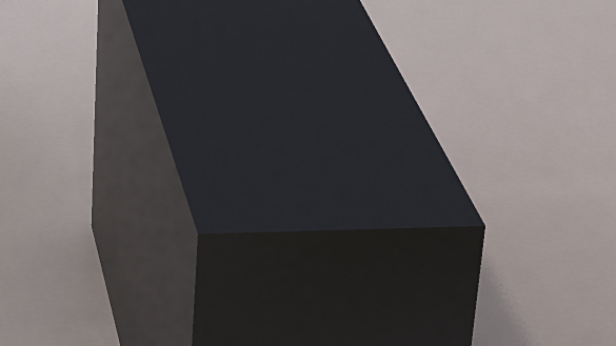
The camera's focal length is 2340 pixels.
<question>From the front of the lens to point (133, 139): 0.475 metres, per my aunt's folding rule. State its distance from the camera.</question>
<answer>0.475 metres</answer>
